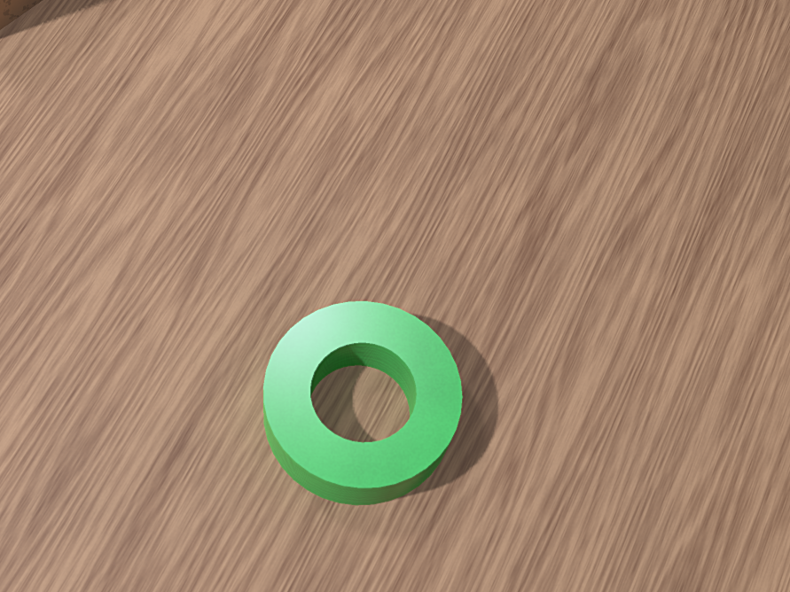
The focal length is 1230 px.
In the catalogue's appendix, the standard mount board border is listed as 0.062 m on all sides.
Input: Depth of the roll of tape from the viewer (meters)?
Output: Its depth is about 0.377 m.
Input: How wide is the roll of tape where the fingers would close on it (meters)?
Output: Looks like 0.059 m.
